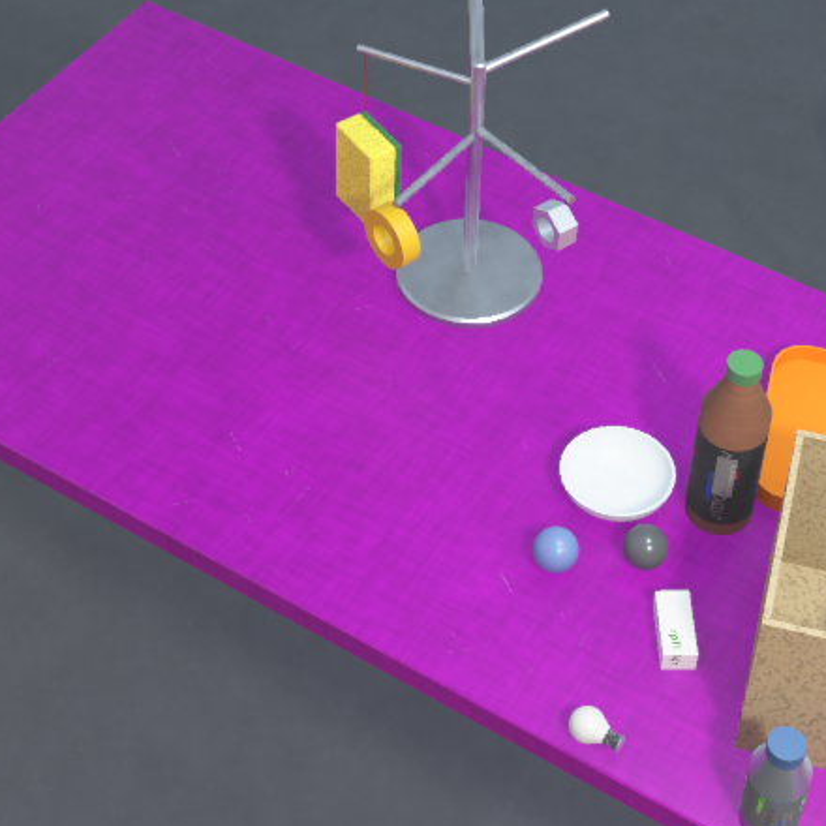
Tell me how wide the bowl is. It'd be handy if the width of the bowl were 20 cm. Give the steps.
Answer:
Distance ≈ 188.0 cm
Edges: (562, 474), (674, 474)
Size in pixels = 674 − 562 = 112 px
Focal length ≈ 2090 px
Actual size = distance × size in pixels ÷ focal length = 188.0 × 112 ÷ 2090 = 10.1 cm
